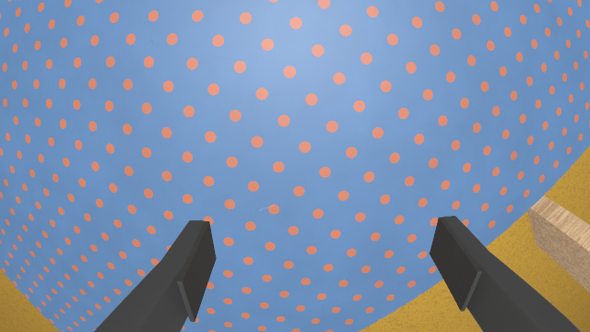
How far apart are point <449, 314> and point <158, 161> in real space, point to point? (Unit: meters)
Around 1.388m.
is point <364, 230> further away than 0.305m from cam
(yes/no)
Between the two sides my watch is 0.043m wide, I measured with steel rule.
no
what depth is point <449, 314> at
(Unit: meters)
It's 1.12m away.
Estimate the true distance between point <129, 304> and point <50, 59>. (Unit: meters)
0.206m
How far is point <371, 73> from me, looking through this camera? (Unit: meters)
That's 0.176m.
